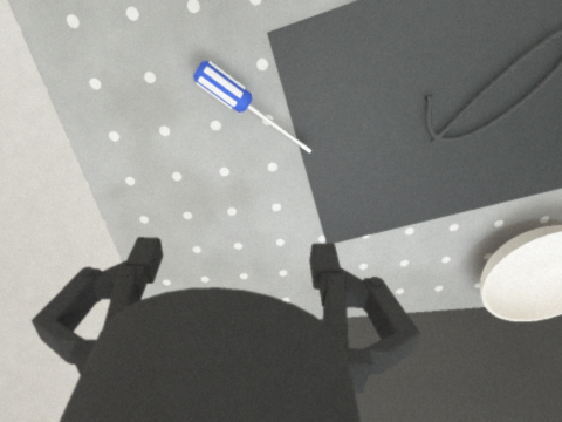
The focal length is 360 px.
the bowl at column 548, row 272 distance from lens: 0.444 meters
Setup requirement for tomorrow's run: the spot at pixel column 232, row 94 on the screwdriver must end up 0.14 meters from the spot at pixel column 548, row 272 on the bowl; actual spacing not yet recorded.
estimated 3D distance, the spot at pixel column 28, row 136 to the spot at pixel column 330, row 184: 1.251 meters
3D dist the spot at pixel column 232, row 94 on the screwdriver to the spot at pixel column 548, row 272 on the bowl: 0.422 meters
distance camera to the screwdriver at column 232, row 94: 0.289 meters
